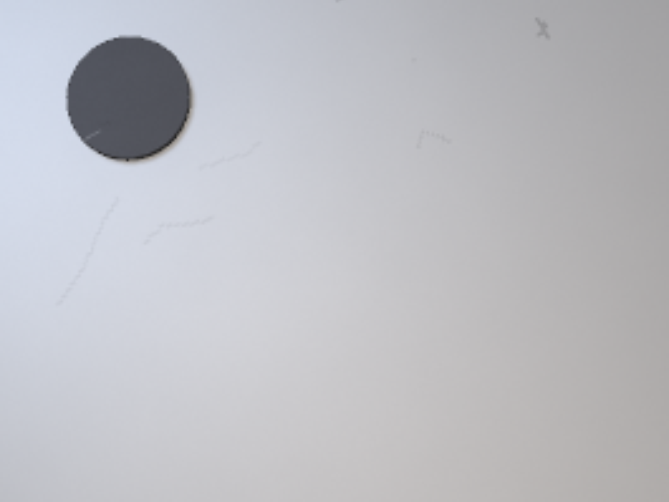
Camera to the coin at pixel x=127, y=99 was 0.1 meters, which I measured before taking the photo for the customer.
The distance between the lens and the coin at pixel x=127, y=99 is 0.1 meters.
